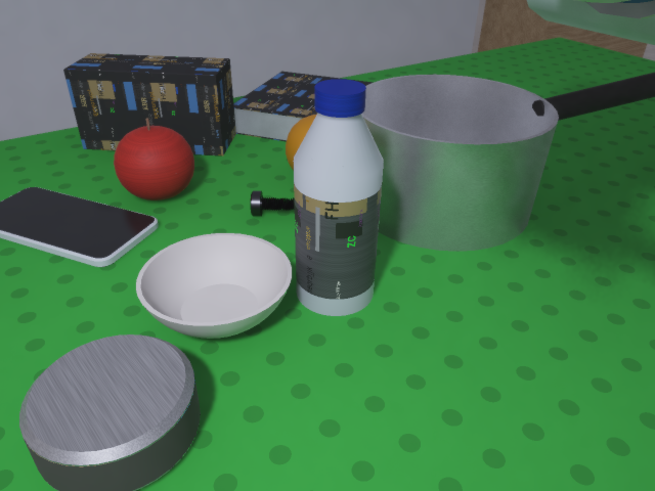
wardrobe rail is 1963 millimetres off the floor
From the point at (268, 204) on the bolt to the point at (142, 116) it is 198 millimetres.
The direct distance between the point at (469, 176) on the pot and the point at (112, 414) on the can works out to 288 millimetres.
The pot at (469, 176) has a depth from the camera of 409 millimetres.
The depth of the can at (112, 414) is 265 millimetres.
